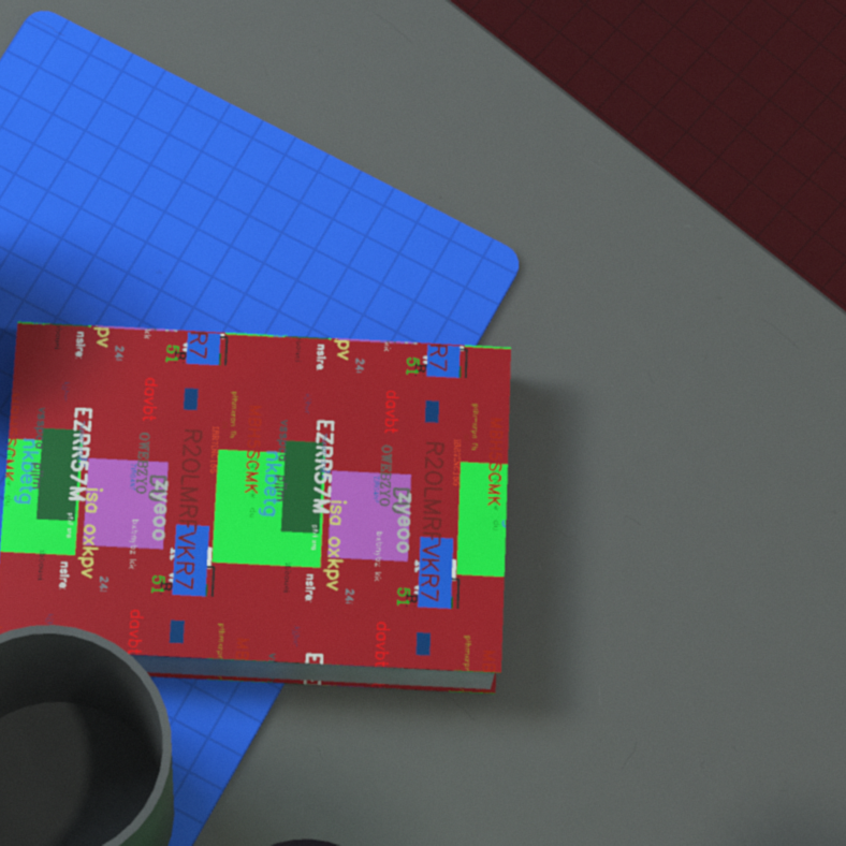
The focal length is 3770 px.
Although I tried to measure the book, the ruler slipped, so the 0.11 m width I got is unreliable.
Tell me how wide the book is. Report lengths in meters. 0.13
